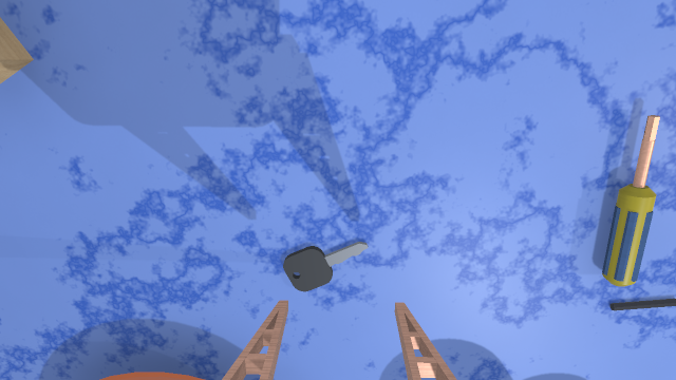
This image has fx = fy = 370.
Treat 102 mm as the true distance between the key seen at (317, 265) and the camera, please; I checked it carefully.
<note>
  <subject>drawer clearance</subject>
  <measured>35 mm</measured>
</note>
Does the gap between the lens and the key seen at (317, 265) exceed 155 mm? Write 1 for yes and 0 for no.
0
